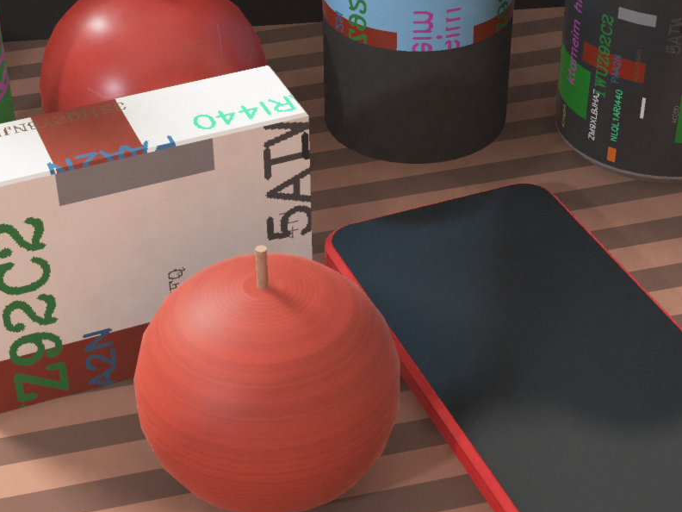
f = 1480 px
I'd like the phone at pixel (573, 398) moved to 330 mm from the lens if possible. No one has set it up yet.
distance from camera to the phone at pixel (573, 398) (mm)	370
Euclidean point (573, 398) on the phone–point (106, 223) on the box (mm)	123
